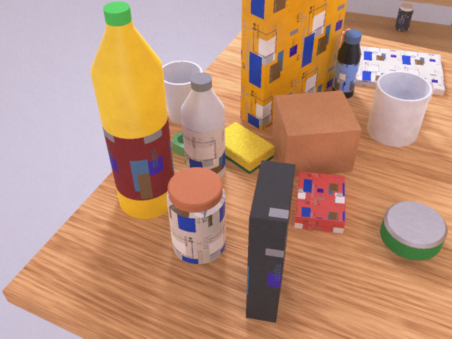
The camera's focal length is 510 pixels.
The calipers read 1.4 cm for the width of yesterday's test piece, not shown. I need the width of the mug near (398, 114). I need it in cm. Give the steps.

Distance ≈ 84.0 cm
Endpoints: (373, 100), (423, 117)
Apparent size = √((423 - 373)² + (117 - 100)²) = 53 px
Physical size = distance · apparent size / focal length = 84.0 · 53 / 510 = 8.7 cm
